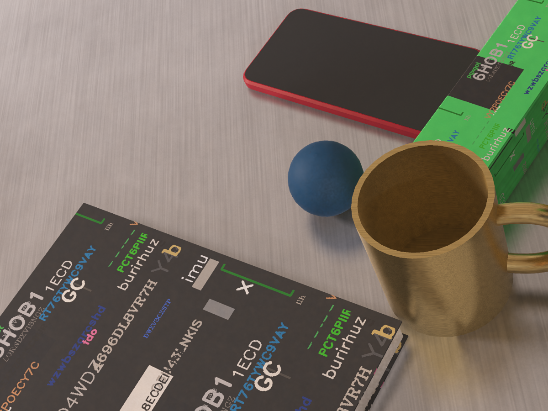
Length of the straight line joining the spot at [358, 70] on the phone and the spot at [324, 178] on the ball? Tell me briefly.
Around 109 millimeters, point to point.
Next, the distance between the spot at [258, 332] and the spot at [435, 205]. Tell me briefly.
~114 millimeters
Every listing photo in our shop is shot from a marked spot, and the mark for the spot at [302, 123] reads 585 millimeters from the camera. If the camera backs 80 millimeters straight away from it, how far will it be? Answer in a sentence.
Going by the figure you gave, it's 665 millimeters.
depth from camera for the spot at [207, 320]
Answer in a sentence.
The camera is 502 millimeters from the spot at [207, 320].
